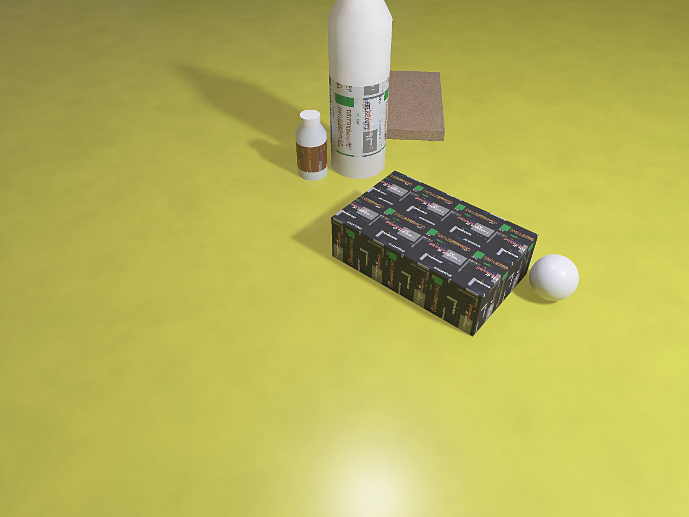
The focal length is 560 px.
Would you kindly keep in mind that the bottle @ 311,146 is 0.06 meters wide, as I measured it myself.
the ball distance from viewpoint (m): 0.847
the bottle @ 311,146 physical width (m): 0.06
